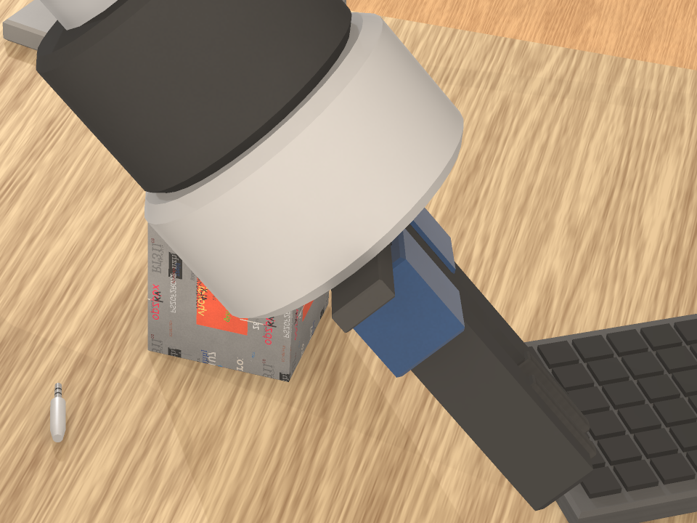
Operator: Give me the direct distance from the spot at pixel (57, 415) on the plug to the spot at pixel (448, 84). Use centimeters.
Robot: 39.2 cm
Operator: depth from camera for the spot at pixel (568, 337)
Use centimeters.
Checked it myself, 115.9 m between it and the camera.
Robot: Roughly 115.9 cm. The 115.9 m figure must have the wrong number or unit.
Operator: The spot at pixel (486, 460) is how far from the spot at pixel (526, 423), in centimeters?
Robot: 50.4 cm
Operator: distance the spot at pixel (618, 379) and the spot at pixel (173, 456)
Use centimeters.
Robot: 22.4 cm
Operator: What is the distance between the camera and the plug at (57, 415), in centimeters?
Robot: 109.8 cm
